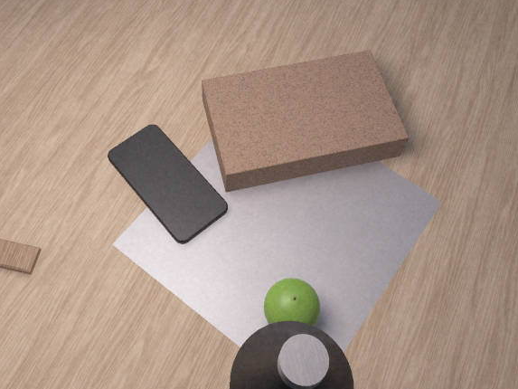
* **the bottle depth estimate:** 394mm
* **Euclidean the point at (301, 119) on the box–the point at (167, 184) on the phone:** 182mm
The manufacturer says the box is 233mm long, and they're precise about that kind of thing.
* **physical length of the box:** 233mm
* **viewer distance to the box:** 789mm
